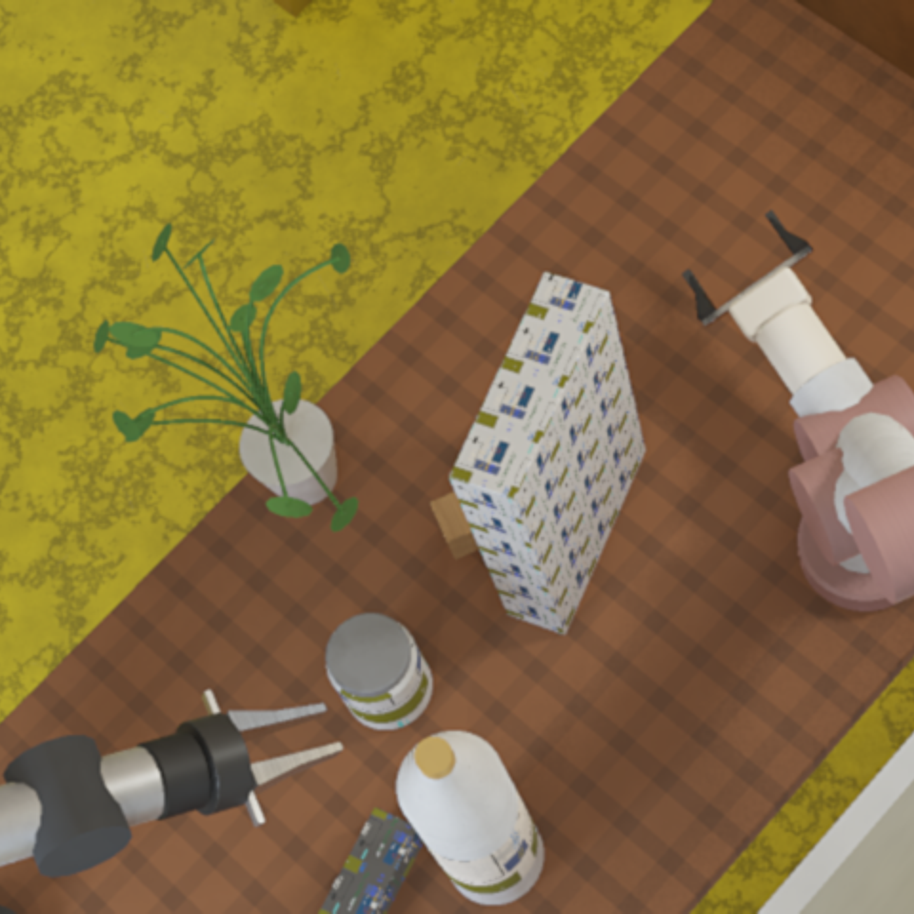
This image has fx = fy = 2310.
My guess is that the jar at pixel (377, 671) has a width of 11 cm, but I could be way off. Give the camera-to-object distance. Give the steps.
Real size ~ 7.9 cm
Endpoints: (342, 695), (416, 645)
Size in the image = sqrt((416 - 342)**2 + (695 - 645)**2) = 89 px
Distance = focal length * real size / size in the image = 2310 * 7.9 / 89 = 205.0 cm
